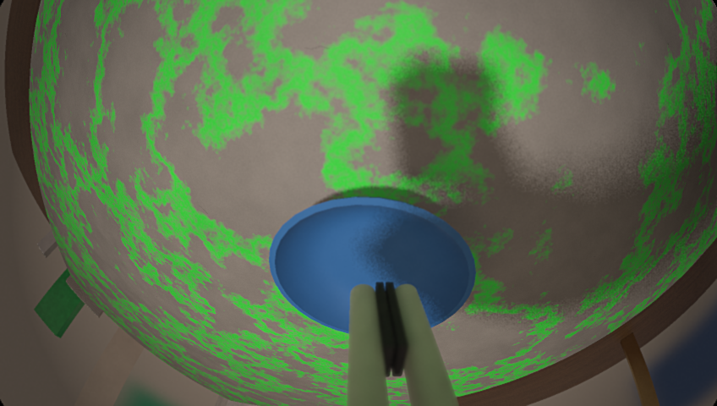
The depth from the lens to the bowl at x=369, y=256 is 13 cm.
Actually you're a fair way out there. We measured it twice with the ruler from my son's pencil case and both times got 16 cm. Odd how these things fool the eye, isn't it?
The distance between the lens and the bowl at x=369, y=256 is 16 cm.
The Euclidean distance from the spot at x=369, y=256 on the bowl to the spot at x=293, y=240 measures 5 cm.
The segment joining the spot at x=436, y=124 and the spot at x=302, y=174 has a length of 8 cm.
